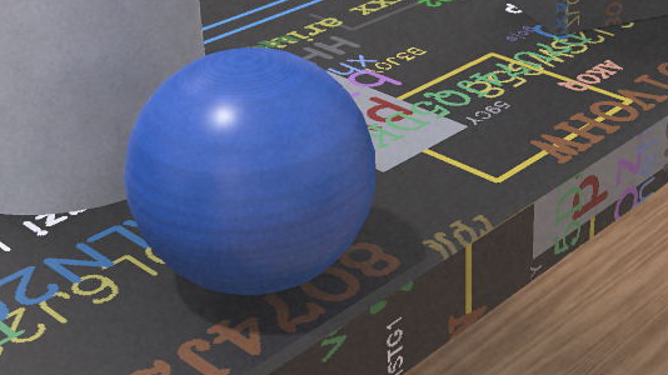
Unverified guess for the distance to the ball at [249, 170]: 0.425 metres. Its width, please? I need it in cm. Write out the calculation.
Distance from the camera ≈ 24.9 cm
Endpoints: (161, 259), (337, 83)
Span in pixels = √((337 - 161)² + (259 - 83)²) = 249 px
Focal length ≈ 1140 px
Physical span = distance from the camera · span in pixels / focal length = 24.9 · 249 / 1140 = 5.4 cm
